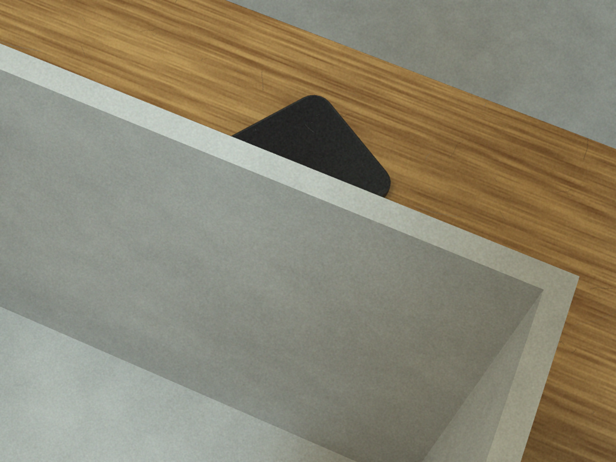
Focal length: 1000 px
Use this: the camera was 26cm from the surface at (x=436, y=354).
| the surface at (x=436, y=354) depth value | 26cm |
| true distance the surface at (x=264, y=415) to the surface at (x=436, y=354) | 12cm |
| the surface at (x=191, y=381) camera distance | 36.5cm |
